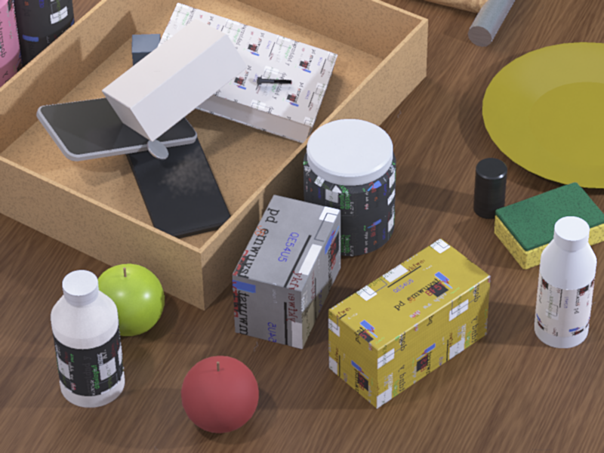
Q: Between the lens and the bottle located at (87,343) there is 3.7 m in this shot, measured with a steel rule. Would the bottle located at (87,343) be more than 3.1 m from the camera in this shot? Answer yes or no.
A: Yes
